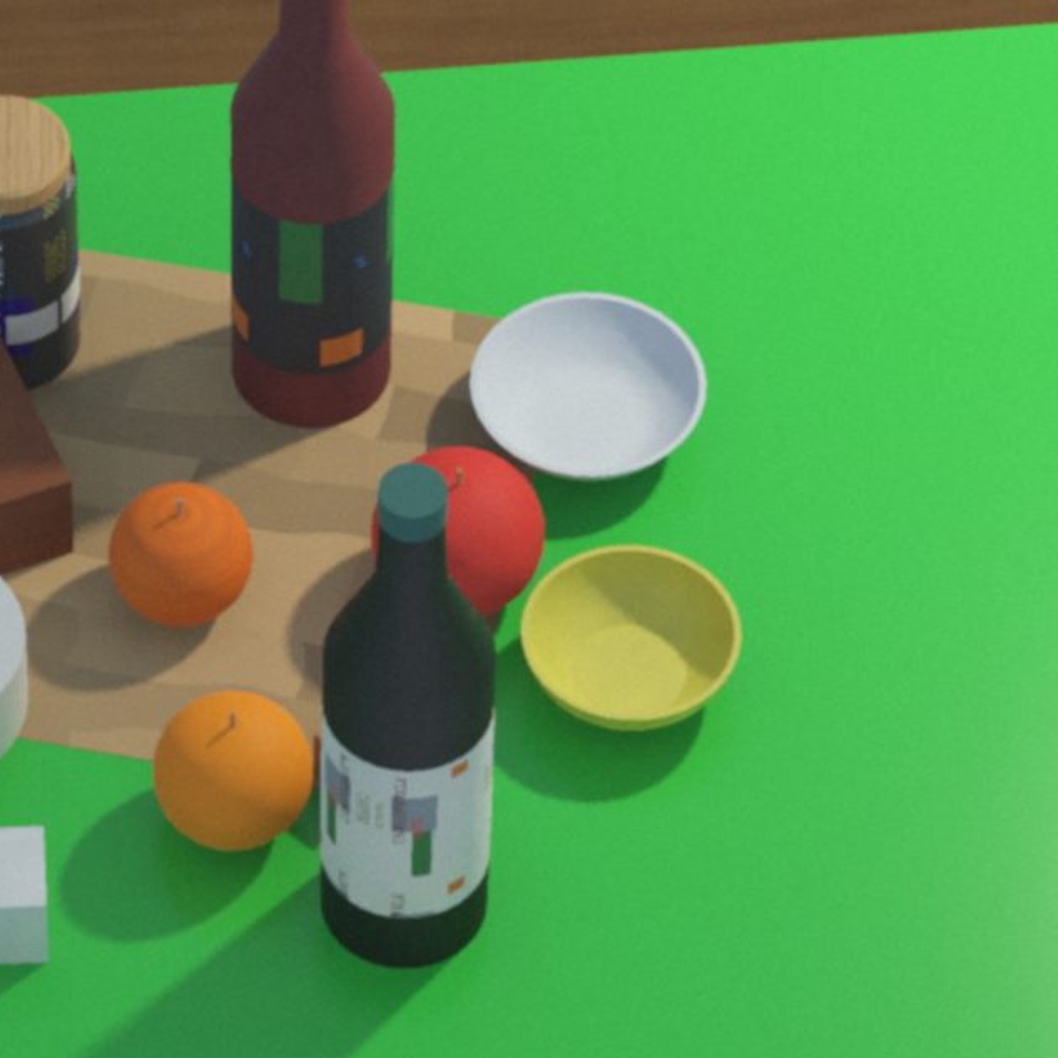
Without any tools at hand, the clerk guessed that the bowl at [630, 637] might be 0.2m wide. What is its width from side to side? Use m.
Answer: 0.1
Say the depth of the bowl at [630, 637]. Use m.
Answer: 4.02
